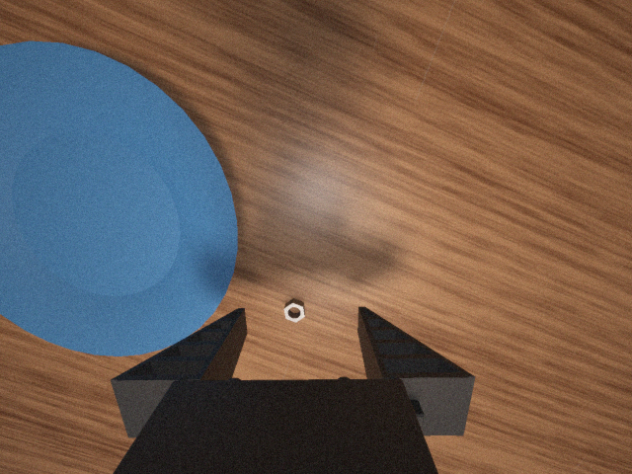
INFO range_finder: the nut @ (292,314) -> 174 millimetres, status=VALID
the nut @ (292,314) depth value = 174 millimetres.
